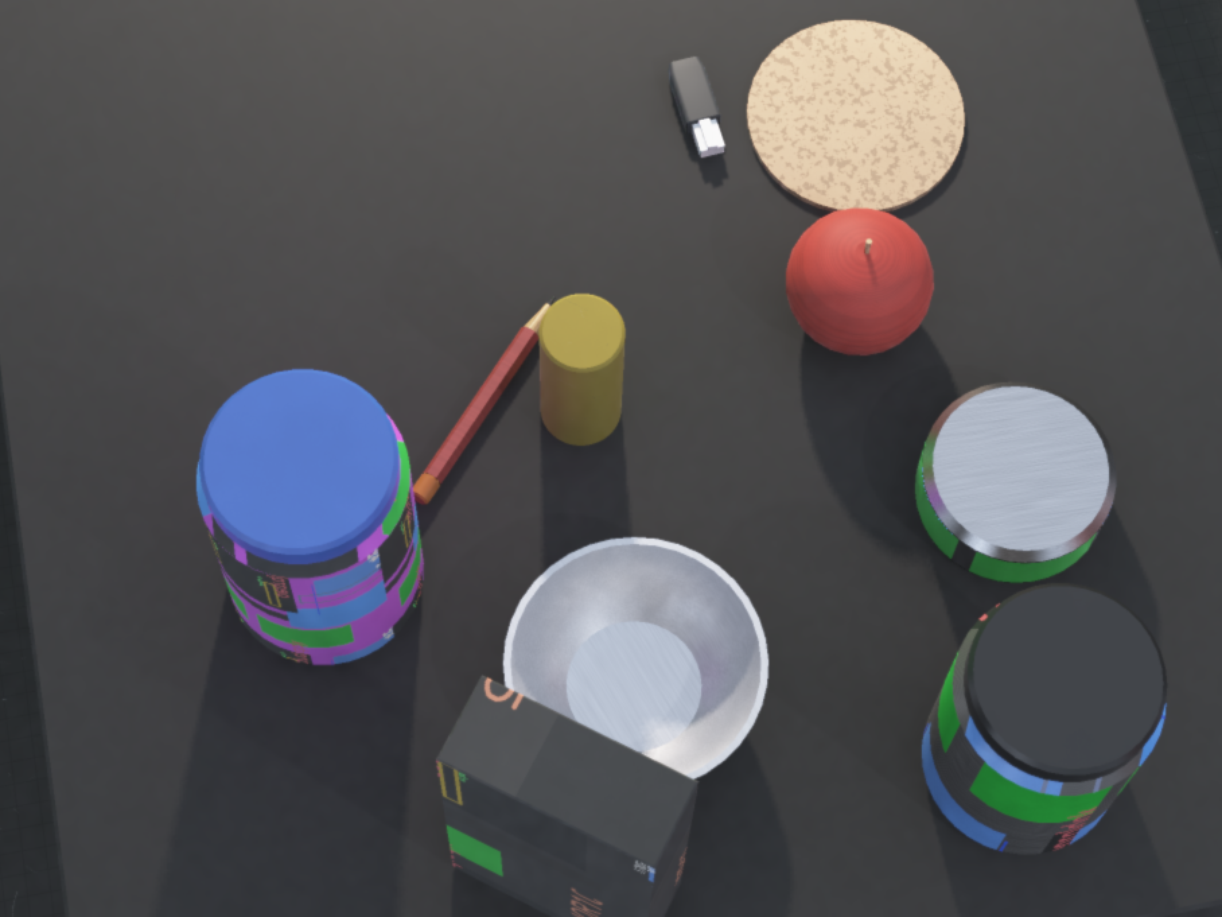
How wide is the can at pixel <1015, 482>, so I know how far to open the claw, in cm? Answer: Somewhere near 8.3 cm.
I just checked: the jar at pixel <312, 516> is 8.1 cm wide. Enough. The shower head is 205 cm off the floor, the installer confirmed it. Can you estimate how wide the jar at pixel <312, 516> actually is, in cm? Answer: 8.1 cm wide.
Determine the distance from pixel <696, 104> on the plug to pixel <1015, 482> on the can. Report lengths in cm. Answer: I get 24.2 cm.
